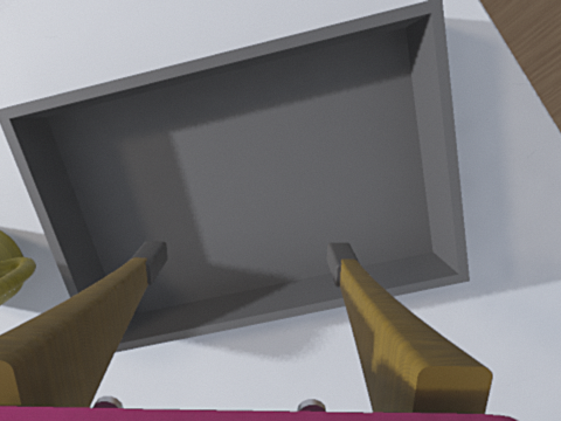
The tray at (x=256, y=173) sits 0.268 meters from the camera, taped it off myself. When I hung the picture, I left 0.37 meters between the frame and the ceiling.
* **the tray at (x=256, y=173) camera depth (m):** 0.268
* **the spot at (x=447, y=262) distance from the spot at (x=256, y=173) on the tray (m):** 0.145
